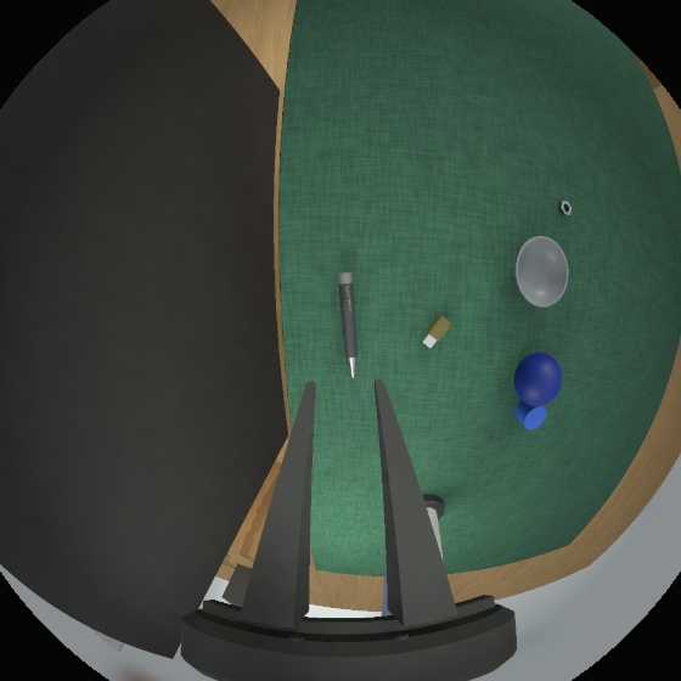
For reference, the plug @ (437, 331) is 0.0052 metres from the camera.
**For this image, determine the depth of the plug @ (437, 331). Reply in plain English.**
About 0.3 metres, going by the photo. Is 0.0052 metres a typo?

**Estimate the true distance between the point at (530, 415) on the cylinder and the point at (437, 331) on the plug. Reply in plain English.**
Close to 0.202 metres.

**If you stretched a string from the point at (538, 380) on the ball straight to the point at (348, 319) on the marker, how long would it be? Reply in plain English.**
~0.253 metres

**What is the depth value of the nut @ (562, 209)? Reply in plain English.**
I'd estimate 0.224 metres.

